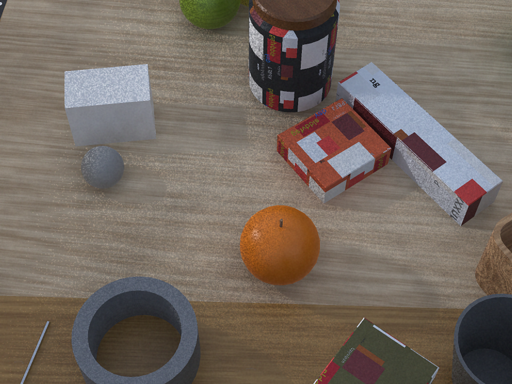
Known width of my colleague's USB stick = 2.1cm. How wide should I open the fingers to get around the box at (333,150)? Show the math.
Distance from the camera ≈ 85.1 cm
Edge pixels: (296, 172), (369, 126)
Apparent size = √((369 - 296)² + (172 - 126)²) = 86 px
Focal length ≈ 880 px
True size = distance from the camera · apparent size / focal length = 85.1 · 86 / 880 = 8.3 cm
